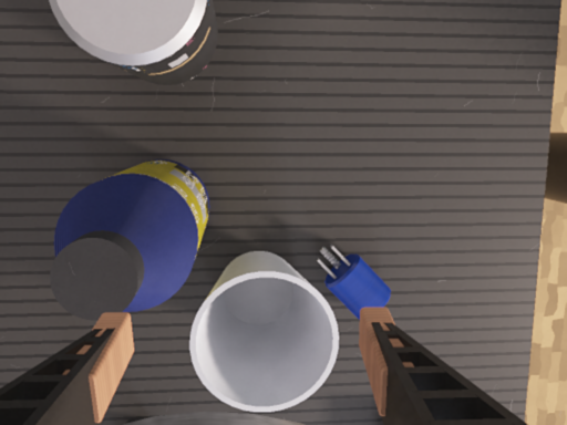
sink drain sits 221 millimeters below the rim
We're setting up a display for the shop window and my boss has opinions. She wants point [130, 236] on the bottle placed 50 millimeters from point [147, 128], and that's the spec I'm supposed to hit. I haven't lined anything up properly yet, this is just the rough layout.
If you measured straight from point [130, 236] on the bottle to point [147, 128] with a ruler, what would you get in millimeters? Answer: 157 millimeters.
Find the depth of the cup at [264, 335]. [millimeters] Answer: 352 millimeters.
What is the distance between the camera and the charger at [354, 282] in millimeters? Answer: 340 millimeters.
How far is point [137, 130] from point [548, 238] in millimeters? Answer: 1062 millimeters.
